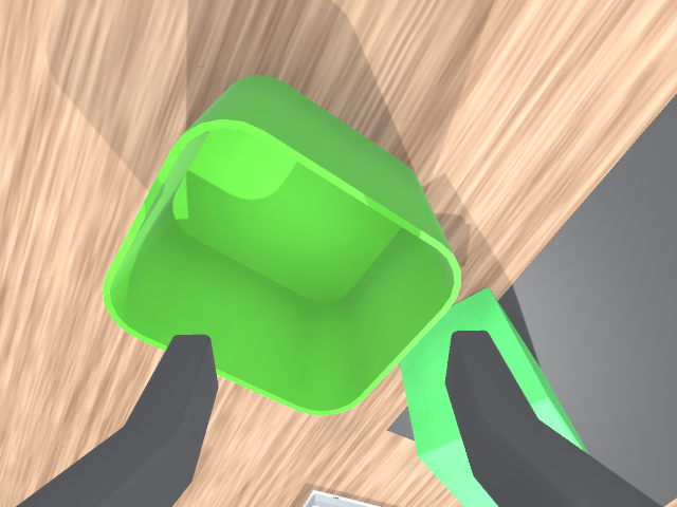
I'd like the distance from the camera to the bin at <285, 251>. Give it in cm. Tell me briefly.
Roughly 21.9 centimetres.
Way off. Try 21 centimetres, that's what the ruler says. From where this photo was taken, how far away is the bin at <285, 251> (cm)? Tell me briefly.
The answer is 21 centimetres.
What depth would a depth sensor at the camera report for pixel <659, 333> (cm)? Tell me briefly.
The camera is 24 centimetres from pixel <659, 333>.
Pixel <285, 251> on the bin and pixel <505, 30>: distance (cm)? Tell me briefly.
It comes to 12.1 centimetres.
